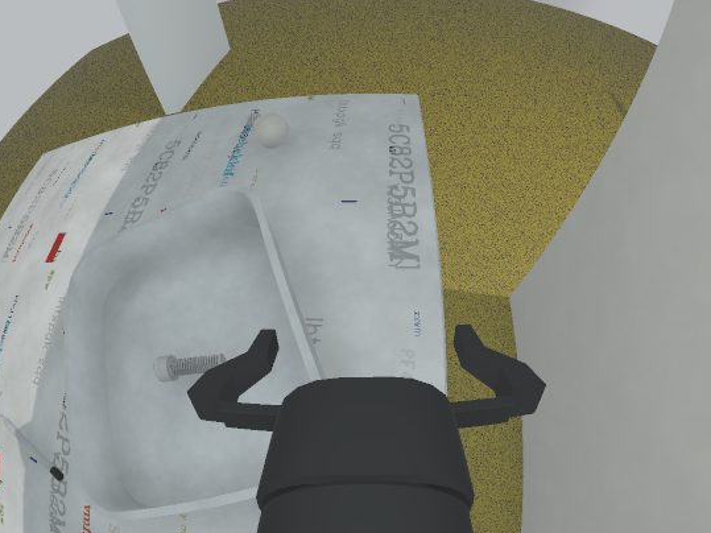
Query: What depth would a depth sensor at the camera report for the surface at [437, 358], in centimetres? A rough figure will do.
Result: ~21 cm.
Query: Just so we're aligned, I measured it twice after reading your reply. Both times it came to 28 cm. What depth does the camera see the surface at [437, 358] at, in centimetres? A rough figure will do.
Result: 28 cm.
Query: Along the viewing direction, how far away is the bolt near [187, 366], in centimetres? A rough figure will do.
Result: ~26 cm.
